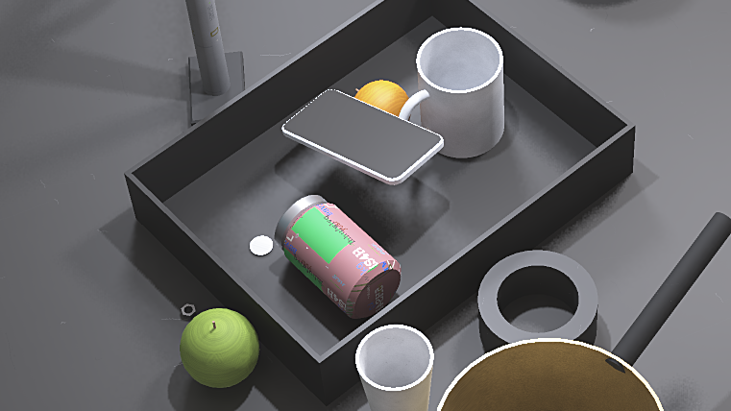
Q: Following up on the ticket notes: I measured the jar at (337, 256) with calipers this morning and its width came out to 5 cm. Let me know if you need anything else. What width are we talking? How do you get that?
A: Real span = 5.0 cm (as stated)
There's nothing to calculate: the width is 5.0 cm.
